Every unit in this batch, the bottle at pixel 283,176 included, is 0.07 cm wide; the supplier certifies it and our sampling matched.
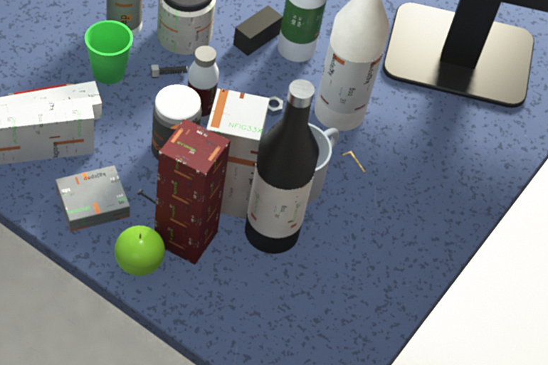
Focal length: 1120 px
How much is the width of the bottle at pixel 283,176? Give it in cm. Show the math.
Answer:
0.07 cm can't be right, so I'll go by the picture.
Distance ≈ 141.0 cm
Endpoints: (256, 161), (314, 171)
Size in the image = √((314 - 256)² + (171 - 161)²) = 59 px
Physical size = distance × size in the image / focal length = 141.0 × 59 / 1120 = 7.4 cm
